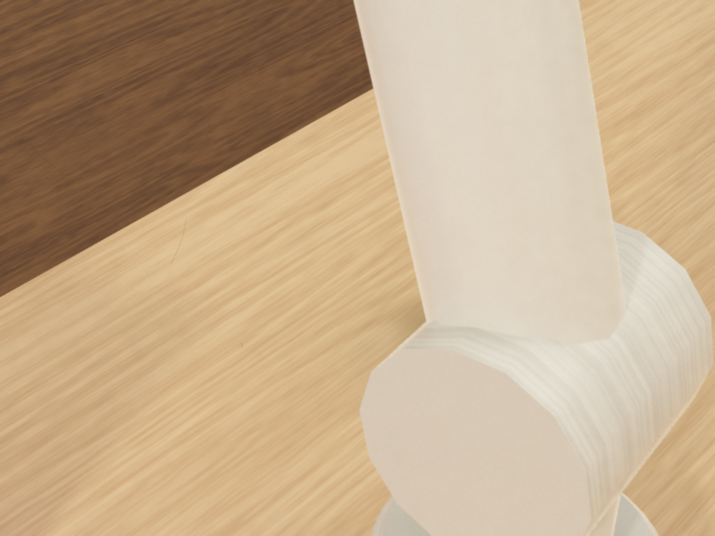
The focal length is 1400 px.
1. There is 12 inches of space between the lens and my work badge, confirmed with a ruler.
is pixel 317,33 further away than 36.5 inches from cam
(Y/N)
Y
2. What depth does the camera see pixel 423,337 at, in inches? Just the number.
14.6
